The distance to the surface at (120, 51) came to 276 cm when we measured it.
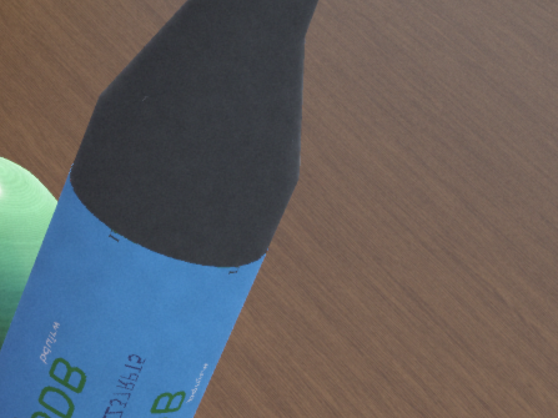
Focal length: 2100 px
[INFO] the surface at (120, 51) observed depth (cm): 276
